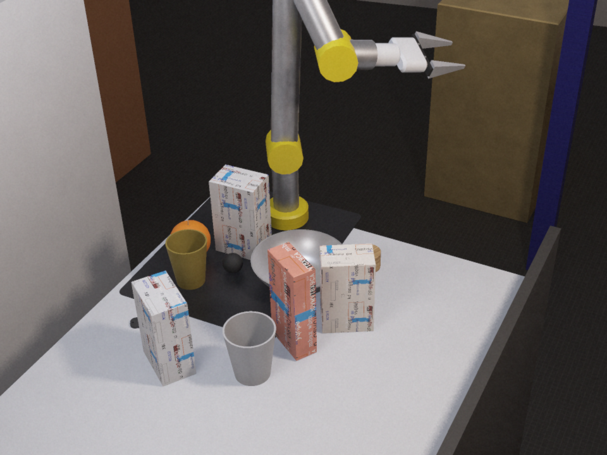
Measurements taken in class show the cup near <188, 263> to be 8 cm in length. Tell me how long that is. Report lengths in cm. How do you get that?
Physical size ≈ 8.0 cm (your figure)
No estimate is needed, so the answer is 8.0 cm.
